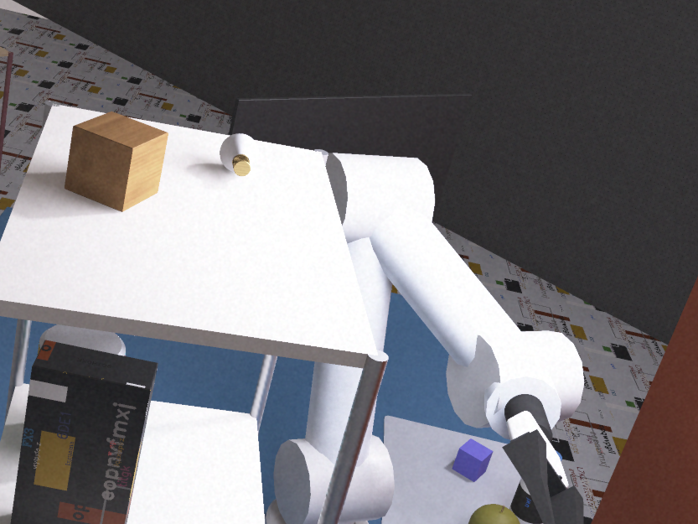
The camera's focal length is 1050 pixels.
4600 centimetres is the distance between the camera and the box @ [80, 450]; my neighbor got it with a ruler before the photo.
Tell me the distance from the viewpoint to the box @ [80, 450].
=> Roughly 78.8 centimetres. The 4600 centimetres figure must have the wrong number or unit.
